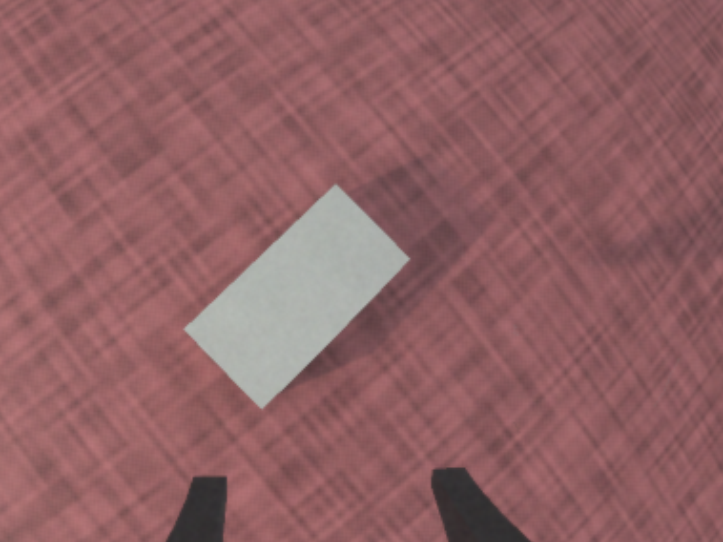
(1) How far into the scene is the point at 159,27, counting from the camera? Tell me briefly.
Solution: Approximately 20.9 centimeters.
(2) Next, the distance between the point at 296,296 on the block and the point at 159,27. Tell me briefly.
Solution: 11.3 centimeters
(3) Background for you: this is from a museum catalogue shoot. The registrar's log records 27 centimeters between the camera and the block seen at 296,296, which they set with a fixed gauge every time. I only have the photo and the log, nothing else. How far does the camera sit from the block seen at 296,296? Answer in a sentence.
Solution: No need to estimate: it's 27 centimeters.
